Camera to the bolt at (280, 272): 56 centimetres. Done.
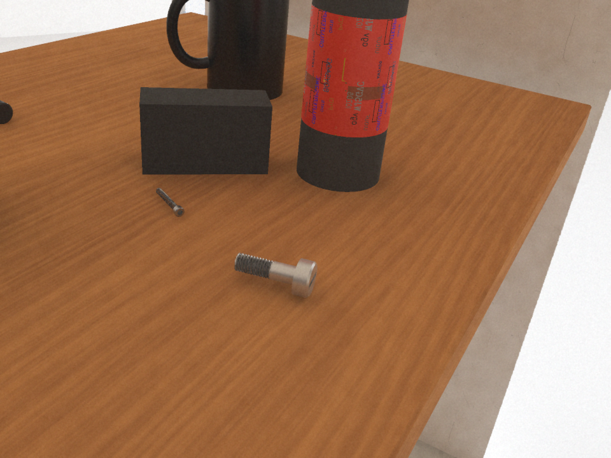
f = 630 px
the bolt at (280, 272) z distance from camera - 56 centimetres
